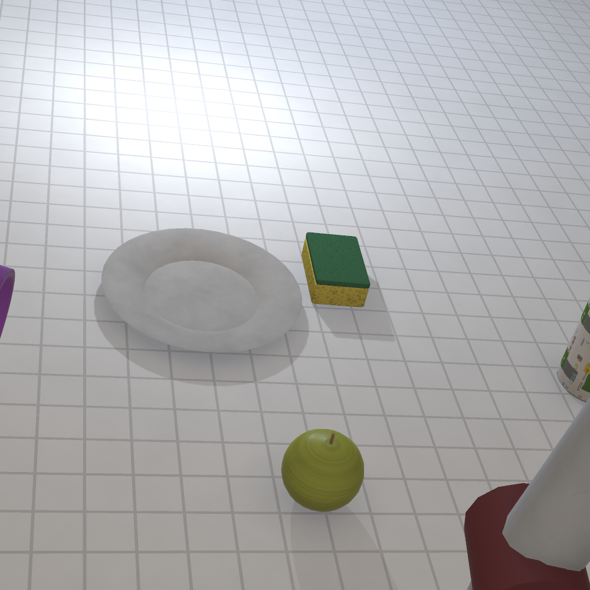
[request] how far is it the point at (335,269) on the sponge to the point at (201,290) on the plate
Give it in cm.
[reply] about 13.8 cm
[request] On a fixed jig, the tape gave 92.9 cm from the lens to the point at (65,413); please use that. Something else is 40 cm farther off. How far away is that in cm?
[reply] 132.9 cm
